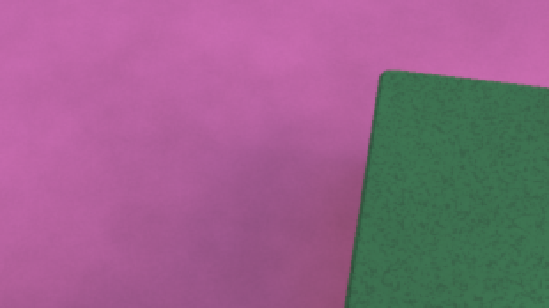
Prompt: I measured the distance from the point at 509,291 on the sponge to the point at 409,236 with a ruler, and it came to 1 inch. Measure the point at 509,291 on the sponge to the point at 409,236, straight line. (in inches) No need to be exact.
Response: The 3D distance between the point at 509,291 on the sponge and the point at 409,236 comes to 1 inch.

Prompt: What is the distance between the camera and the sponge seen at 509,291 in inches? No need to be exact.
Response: Relative to the camera, the sponge seen at 509,291 sits at a depth of 8 inches.

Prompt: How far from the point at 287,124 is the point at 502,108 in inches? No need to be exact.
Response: In the real scene, the point at 502,108 and the point at 287,124 are separated by 3 inches, point to point.

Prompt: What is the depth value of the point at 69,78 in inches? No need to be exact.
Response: The distance from the camera to the point at 69,78 is 12 inches.

